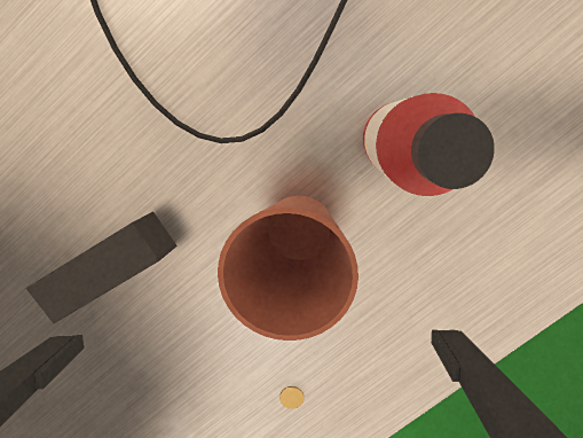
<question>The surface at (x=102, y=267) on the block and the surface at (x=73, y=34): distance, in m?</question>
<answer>Straight line: 0.161 m.</answer>
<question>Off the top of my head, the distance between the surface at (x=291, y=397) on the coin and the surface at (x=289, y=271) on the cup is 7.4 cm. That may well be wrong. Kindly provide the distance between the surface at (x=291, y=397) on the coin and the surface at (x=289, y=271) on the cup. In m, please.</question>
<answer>Just about 0.119 m.</answer>
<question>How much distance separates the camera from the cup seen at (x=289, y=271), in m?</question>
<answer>That's 0.28 m.</answer>
